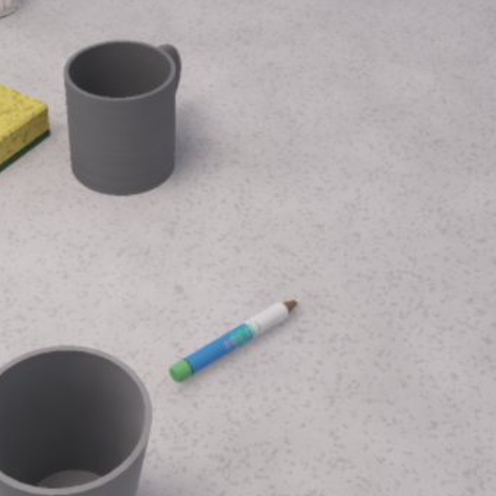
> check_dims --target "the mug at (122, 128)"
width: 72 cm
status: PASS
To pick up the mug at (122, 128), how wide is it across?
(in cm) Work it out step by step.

72 cm can't be right, so I'll go by the picture.
Depth ≈ 65.6 cm
Edges: (68, 117), (174, 117)
Size in the image = 174 - 68 = 106 px
Focal length ≈ 970 px
Physical size = depth * size in the image / focal length = 65.6 * 106 / 970 = 7.2 cm
